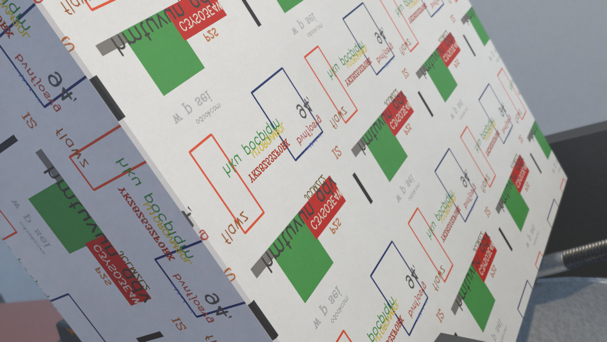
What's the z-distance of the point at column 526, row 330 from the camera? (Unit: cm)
I'd estimate 29 centimeters.
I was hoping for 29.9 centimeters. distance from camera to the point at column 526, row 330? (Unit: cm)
That's 29 centimeters.
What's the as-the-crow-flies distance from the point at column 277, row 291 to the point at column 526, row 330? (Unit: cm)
My estimate is 16.7 centimeters.
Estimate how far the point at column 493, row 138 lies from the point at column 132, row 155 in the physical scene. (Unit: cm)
Roughly 16.5 centimeters in a straight line.
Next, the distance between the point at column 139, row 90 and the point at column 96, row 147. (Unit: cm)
That's roughly 1.5 centimeters.
